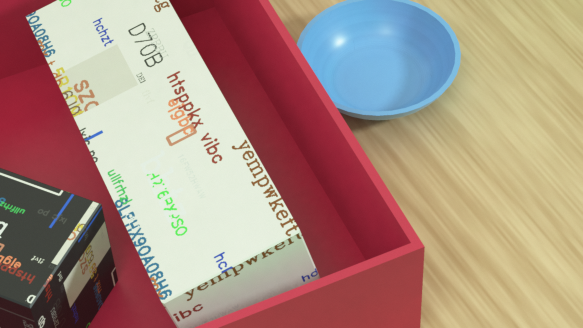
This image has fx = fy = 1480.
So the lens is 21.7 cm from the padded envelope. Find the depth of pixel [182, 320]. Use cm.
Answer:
68
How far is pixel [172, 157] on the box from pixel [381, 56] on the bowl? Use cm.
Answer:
18.4
